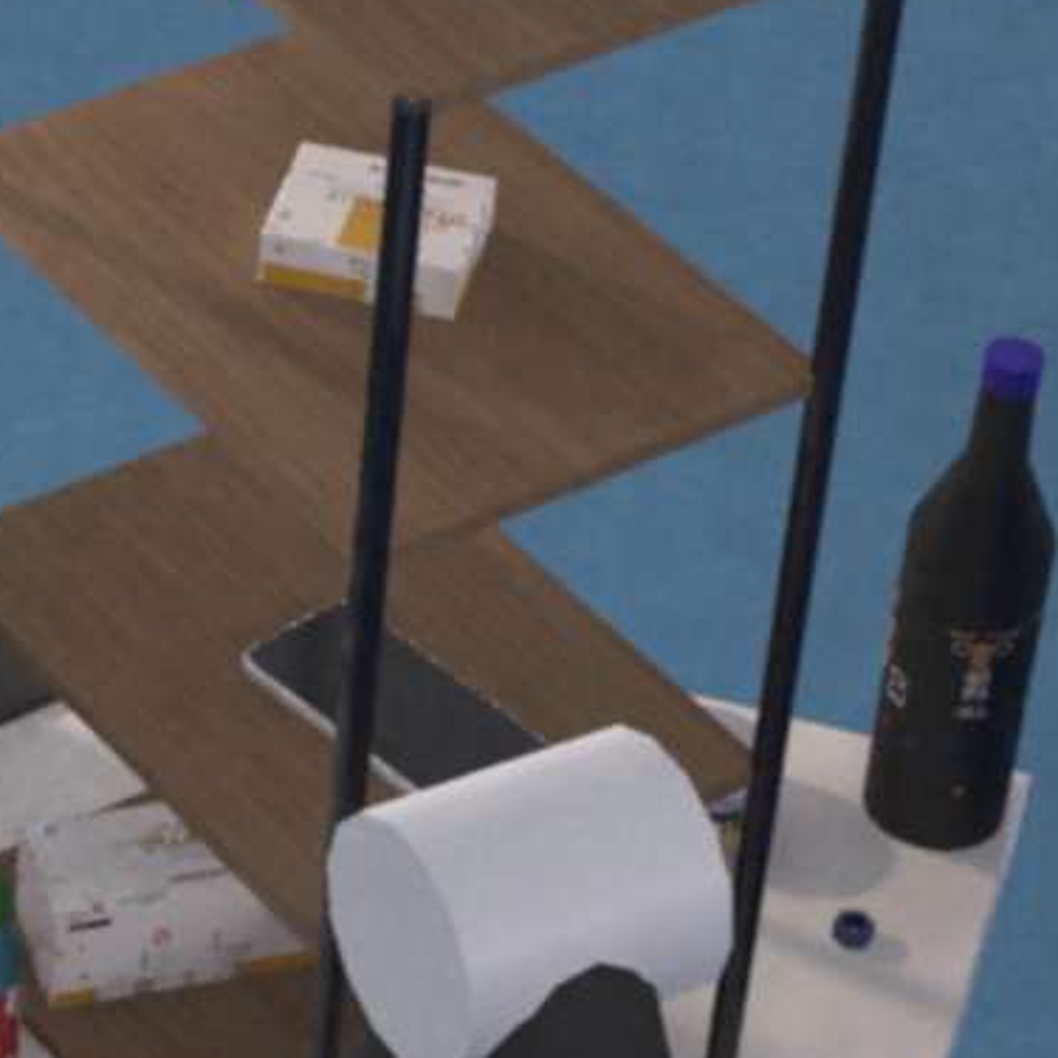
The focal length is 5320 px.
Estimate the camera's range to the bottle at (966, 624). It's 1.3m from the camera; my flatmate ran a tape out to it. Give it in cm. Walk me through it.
Depth = 130.0 cm (as stated)
There's nothing to calculate: the depth is 130.0 cm.
